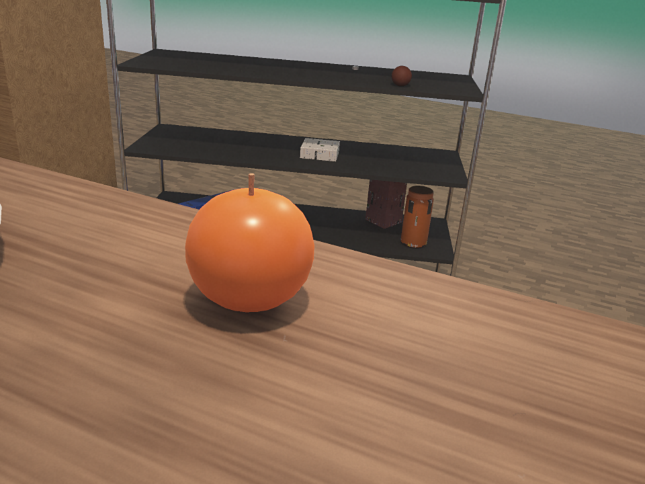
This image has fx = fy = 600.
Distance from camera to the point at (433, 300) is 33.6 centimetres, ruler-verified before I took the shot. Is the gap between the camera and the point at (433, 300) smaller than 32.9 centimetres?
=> No
